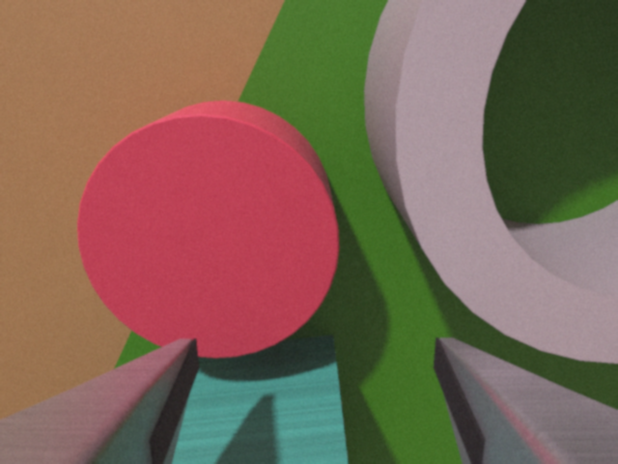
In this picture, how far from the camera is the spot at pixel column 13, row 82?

0.134m

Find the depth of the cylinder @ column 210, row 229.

0.114m

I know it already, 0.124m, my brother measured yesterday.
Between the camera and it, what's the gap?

0.124m

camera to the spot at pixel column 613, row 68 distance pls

0.146m

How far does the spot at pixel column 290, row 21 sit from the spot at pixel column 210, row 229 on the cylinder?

0.064m

